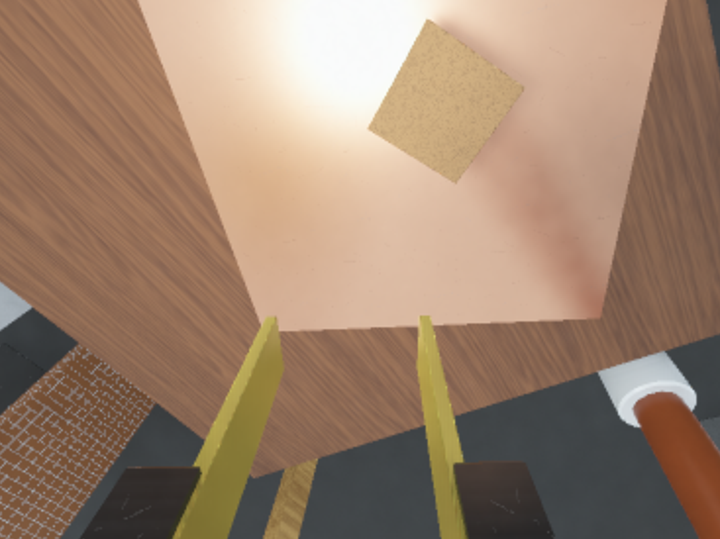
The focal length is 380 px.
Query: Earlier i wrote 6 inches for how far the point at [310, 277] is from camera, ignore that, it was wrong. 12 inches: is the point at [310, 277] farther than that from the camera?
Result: Yep.
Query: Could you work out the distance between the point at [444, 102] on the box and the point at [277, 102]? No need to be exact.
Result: About 6 inches.
